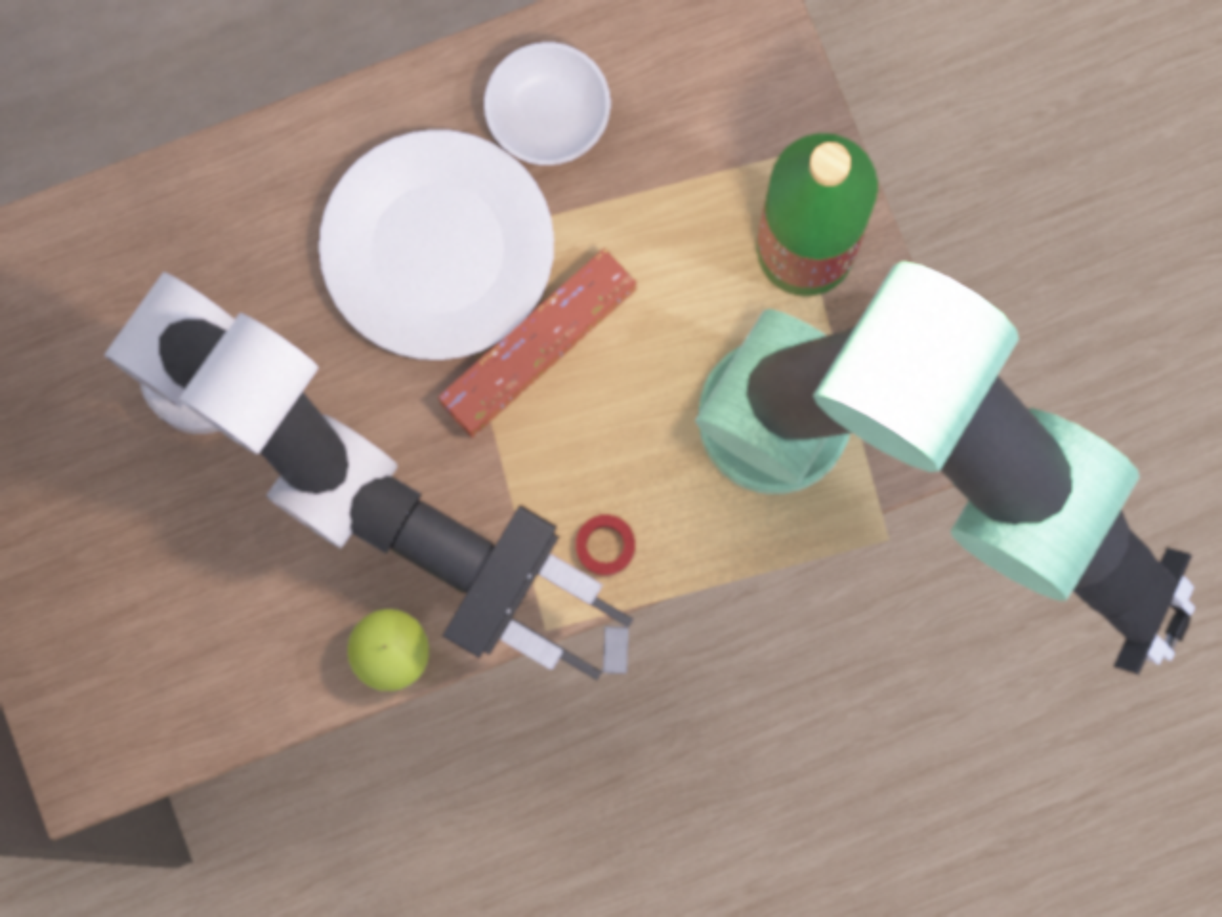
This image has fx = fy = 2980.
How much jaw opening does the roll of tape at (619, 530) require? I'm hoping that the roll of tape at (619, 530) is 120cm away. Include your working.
Depth ≈ 257.7 cm
Edge pixels: (584, 523), (627, 566)
Size in the image = √((627 − 584)² + (566 − 523)²) = 61 px
Physical size = depth × size in the image / focal length = 257.7 × 61 / 2980 = 5.3 cm
